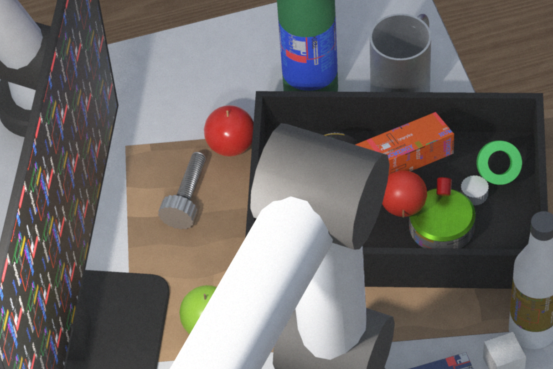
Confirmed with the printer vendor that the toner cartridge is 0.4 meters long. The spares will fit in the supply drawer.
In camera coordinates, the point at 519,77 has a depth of 3.8 meters.
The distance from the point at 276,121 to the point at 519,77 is 1.4 meters.
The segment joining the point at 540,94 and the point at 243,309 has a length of 0.8 meters.
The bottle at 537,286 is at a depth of 2.3 meters.
